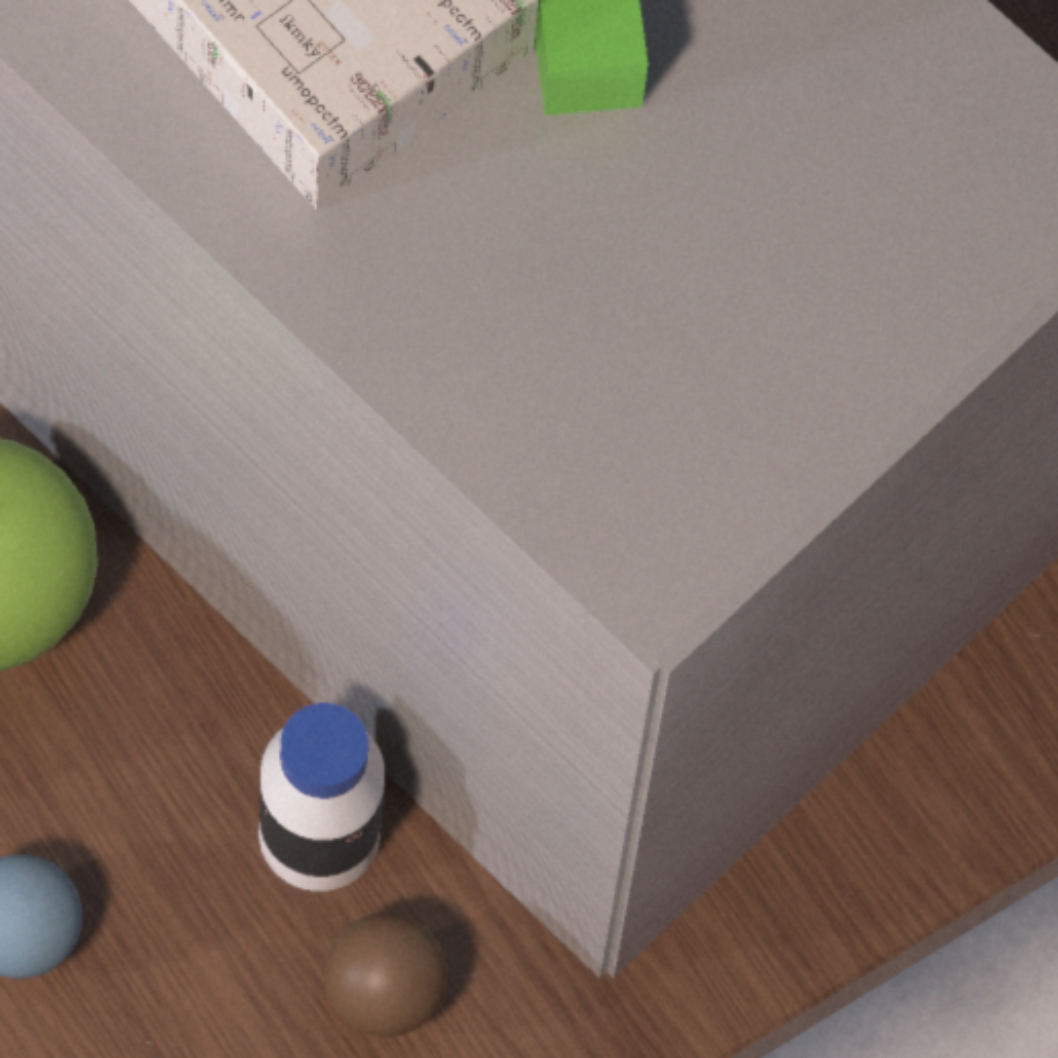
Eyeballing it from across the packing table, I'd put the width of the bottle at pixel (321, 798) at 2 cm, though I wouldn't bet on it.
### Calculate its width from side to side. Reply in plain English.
The width of the bottle at pixel (321, 798) is 4 cm.

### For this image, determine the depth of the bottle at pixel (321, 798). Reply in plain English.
Along the camera's viewing axis, the bottle at pixel (321, 798) is 237 cm out.

